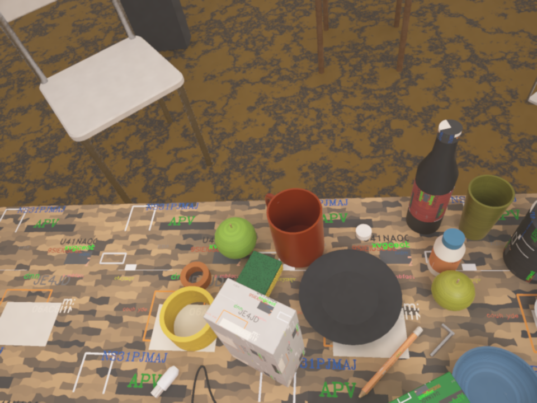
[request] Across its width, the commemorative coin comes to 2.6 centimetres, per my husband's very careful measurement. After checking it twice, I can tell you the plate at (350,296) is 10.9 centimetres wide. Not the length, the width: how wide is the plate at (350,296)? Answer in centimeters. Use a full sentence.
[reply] For the plate at (350,296), the width is 10.9cm.
